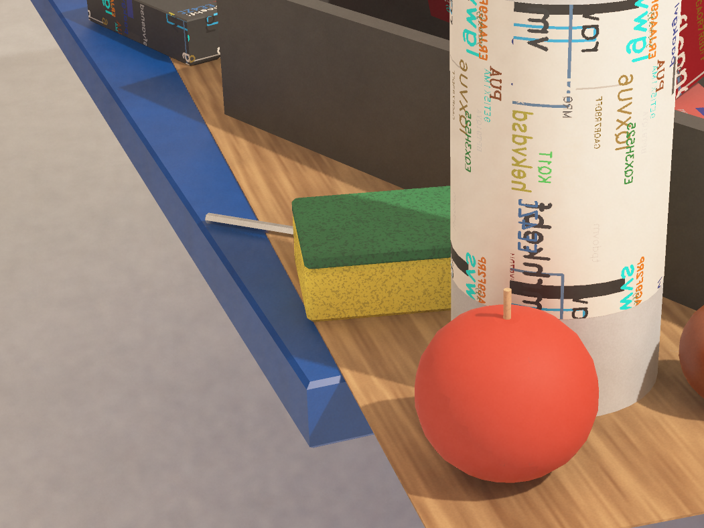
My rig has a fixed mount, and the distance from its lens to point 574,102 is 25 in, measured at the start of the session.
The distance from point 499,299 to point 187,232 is 12.2 in.
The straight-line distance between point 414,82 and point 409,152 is 1.8 in.
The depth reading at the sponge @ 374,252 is 30.6 in.
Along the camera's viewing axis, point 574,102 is 25 in out.
